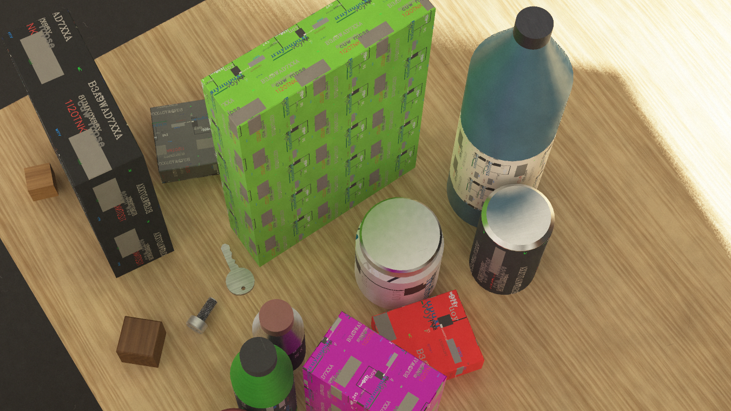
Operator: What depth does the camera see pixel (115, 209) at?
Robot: It's about 108 centimetres away.
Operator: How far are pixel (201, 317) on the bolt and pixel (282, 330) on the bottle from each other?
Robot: Around 14 centimetres, point to point.
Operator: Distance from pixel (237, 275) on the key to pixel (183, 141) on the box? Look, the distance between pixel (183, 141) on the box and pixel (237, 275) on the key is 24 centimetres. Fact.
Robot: It comes to 24 centimetres.
